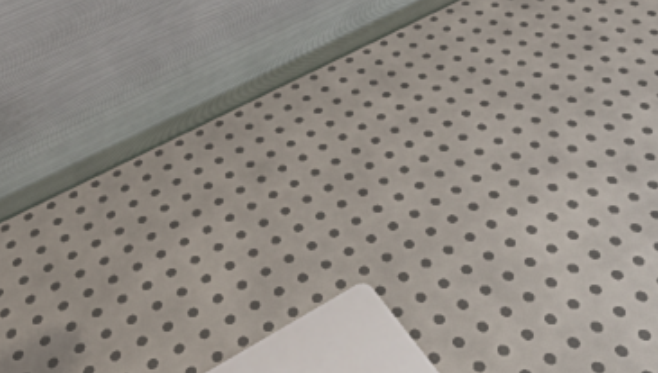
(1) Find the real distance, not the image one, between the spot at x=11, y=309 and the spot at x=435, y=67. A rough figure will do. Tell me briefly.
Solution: The straight-line distance between the spot at x=11, y=309 and the spot at x=435, y=67 is 0.46m.
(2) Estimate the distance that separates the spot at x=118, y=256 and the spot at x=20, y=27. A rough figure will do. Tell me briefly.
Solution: From the spot at x=118, y=256 to the spot at x=20, y=27 it is 0.22m.
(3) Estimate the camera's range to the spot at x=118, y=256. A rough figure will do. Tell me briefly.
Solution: The depth of the spot at x=118, y=256 is 0.54m.
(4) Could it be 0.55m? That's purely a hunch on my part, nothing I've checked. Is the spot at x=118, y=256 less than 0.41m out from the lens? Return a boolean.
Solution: False
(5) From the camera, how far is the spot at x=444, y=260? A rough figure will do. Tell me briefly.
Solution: Seen from the camera, the spot at x=444, y=260 lies at a depth of 0.52m.
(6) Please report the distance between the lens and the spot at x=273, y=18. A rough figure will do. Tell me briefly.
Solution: The spot at x=273, y=18 has a depth from the camera of 0.69m.
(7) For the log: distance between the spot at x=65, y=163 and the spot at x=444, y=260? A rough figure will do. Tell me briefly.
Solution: Measured in 3D, the distance from the spot at x=65, y=163 to the spot at x=444, y=260 is 0.41m.
